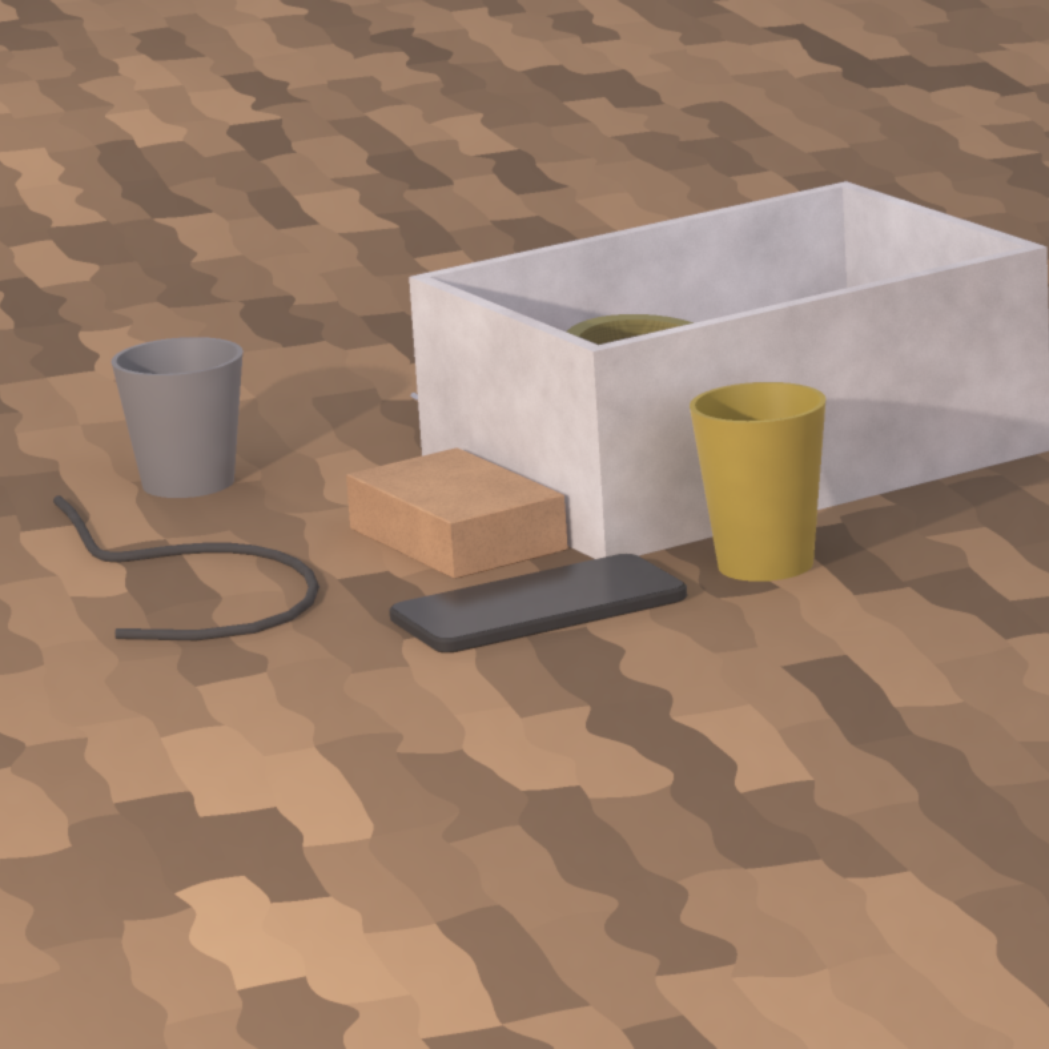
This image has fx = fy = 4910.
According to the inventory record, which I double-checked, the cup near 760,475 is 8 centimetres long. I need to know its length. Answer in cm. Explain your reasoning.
Actual span = 8.0 cm (as stated)
Answer: 8.0 cm
